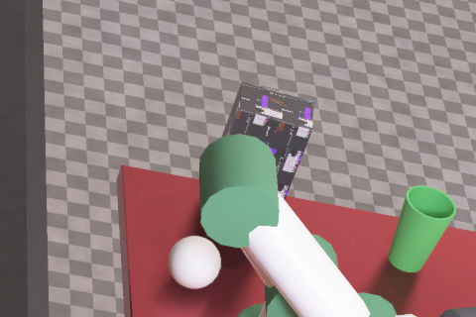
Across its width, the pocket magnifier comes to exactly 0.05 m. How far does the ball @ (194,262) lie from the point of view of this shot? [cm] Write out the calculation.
Actual size: about 6.5 cm
Edges: (169, 262), (220, 262)
Size in the image = 220 - 169 = 51 px
Focal length: about 2230 px
Depth = focal length * actual size / size in the image = 2230 * 6.5 / 51 = 284.2 cm
